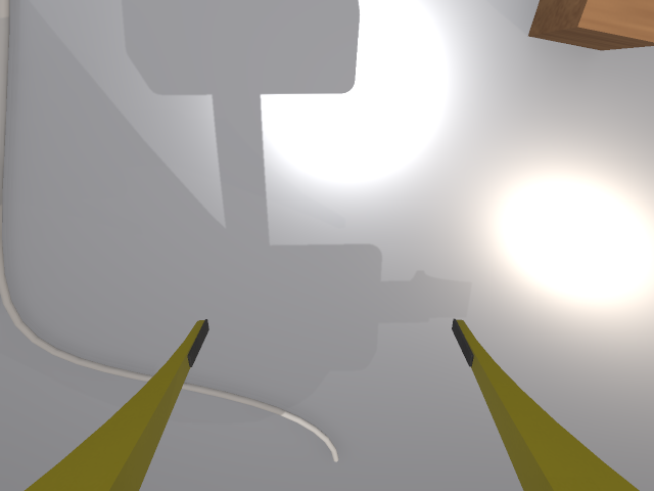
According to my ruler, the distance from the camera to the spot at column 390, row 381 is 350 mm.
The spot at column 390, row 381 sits 350 mm from the camera.
